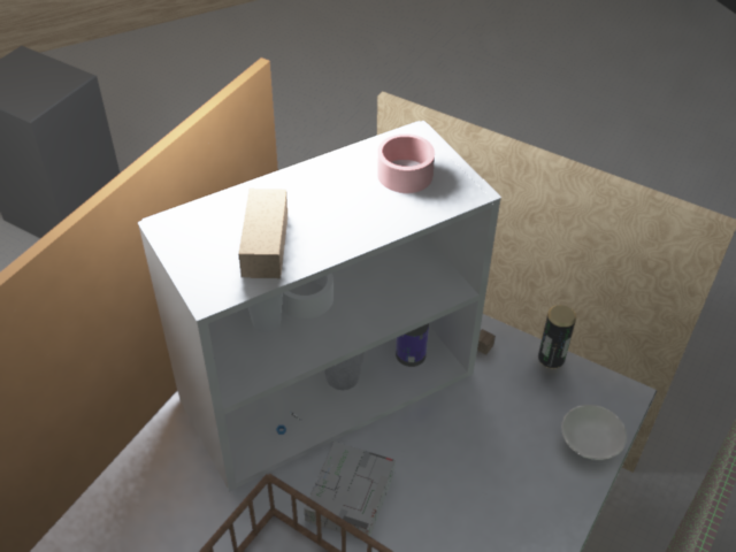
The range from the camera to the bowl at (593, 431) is 5.5 ft.
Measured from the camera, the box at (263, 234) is 4.3 ft away.
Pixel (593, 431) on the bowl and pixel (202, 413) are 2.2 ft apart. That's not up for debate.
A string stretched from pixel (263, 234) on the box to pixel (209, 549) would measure 1.5 ft.
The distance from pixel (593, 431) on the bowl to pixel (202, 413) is 2.2 ft.
